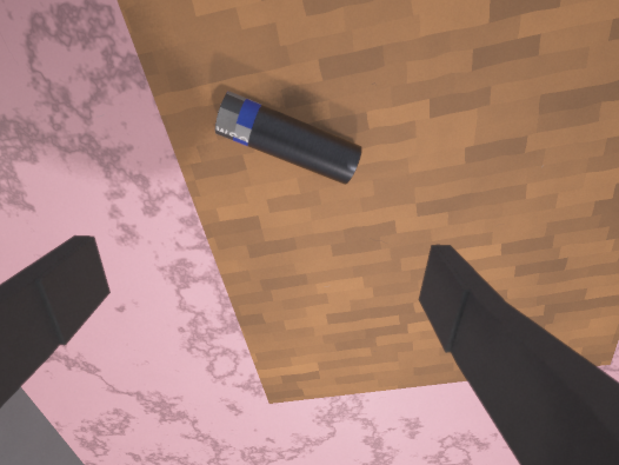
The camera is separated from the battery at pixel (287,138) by 15.6 centimeters.
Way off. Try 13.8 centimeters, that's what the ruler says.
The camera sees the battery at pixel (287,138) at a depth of 13.8 centimeters.
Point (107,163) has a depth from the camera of 16.1 centimeters.
